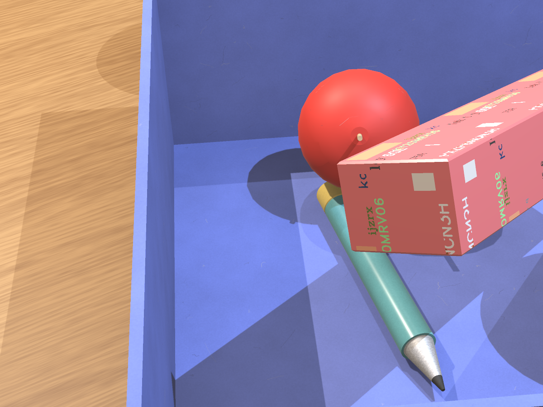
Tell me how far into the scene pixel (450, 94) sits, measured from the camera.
0.575 meters
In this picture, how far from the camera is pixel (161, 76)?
0.513 meters
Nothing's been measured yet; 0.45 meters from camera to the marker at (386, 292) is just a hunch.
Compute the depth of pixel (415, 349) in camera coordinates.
0.44 meters
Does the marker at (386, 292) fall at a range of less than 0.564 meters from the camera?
Yes
